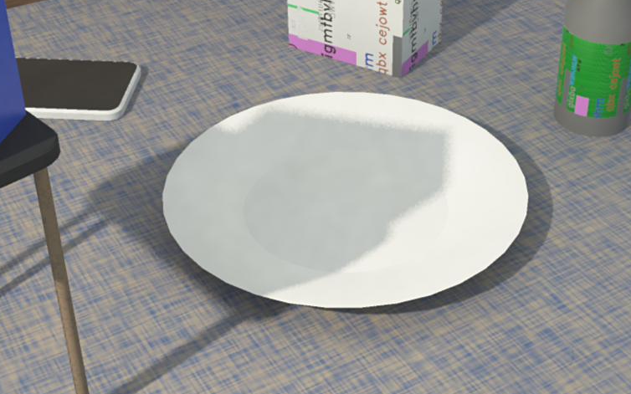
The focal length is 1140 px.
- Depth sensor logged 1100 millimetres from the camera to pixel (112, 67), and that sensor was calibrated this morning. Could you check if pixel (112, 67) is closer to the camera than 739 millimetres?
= Nope
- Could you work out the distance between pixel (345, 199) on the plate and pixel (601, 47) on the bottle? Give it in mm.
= 256
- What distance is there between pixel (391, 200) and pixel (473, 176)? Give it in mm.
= 72
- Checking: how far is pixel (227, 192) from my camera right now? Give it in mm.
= 932
